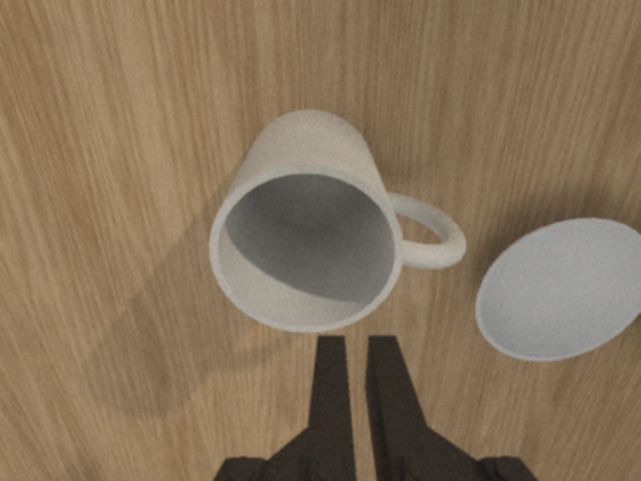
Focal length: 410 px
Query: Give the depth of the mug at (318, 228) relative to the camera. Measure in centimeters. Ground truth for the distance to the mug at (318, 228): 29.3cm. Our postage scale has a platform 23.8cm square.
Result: 29.3cm.
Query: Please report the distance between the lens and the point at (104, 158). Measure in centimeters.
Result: 27.3cm.
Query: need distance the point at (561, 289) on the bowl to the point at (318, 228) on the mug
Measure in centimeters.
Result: 19.7cm.
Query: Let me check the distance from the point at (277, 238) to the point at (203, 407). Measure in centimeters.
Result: 21.6cm.
